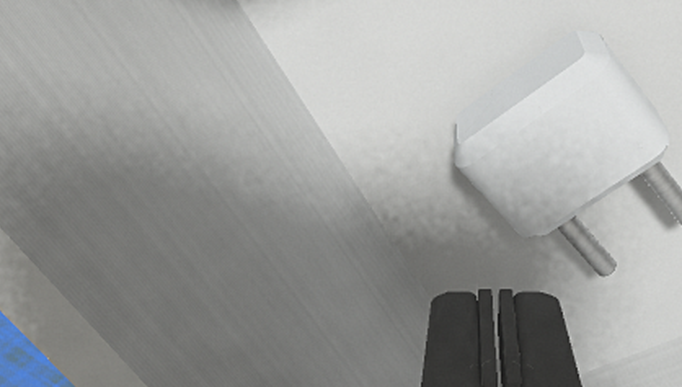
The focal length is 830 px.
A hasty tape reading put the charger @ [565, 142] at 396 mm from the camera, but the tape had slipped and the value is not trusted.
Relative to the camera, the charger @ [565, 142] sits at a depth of 136 mm.
